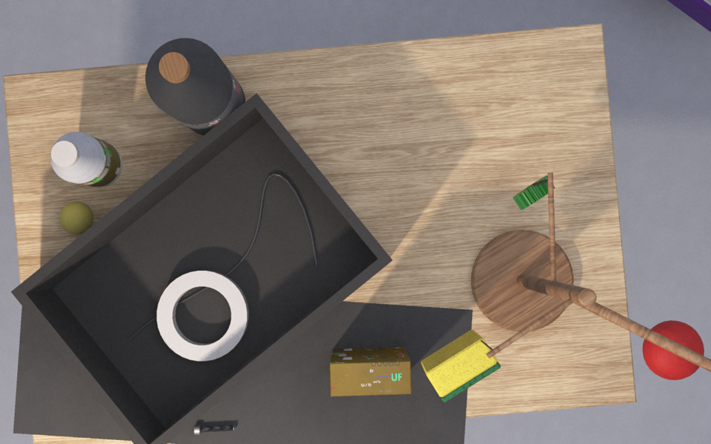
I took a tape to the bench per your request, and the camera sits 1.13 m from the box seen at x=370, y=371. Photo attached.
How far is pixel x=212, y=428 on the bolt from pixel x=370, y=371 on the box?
~0.25 m
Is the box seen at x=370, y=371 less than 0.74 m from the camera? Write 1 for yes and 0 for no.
0
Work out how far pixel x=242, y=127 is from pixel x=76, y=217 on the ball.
~0.21 m
